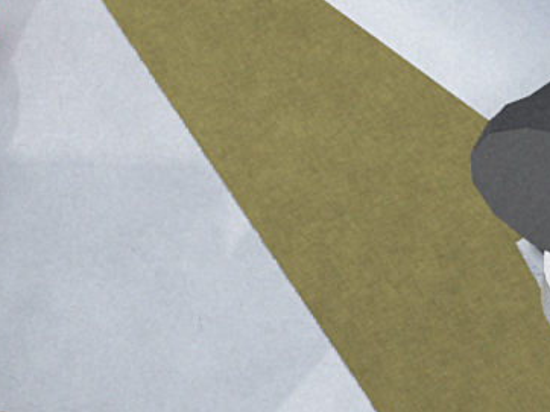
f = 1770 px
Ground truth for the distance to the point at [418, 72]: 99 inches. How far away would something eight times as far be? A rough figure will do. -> 792 inches
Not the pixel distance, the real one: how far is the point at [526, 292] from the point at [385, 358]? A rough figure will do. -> 8 inches
